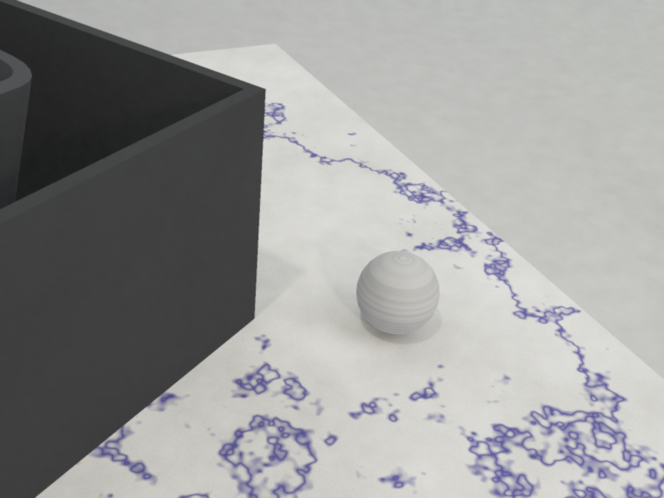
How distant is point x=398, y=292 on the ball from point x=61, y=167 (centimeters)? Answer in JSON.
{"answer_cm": 18.4}
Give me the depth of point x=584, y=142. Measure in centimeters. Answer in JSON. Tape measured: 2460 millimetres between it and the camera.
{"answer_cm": 246}
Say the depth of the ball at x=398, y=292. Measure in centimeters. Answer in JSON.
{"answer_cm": 40}
